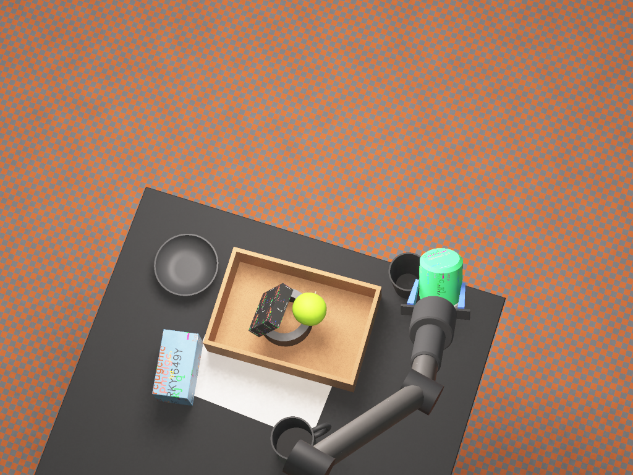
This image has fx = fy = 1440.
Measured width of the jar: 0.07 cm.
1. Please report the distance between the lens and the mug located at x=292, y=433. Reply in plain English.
About 2.78 m.
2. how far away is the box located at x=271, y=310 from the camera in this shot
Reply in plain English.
It's 2.71 m away.
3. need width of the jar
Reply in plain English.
0.07 cm can't be right. It looks like about 0.07 m.
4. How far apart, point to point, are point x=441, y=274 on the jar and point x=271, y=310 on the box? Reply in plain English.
Around 0.4 m.
